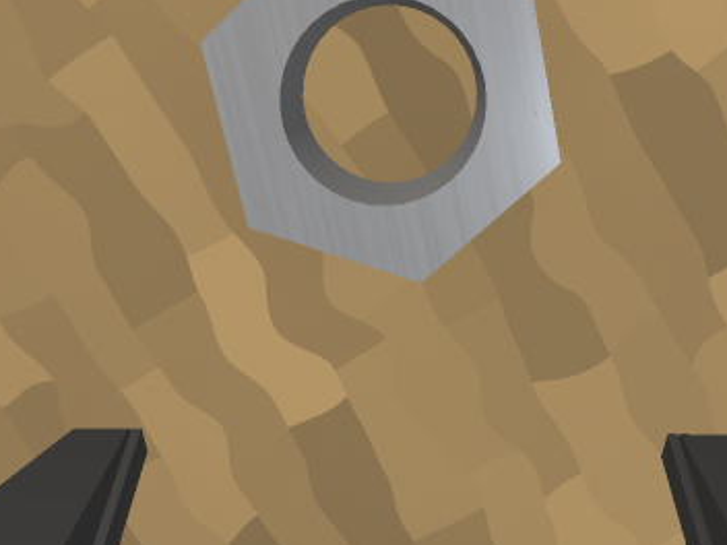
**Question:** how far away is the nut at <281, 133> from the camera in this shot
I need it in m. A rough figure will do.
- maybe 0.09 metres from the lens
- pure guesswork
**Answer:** It's 0.11 metres away.

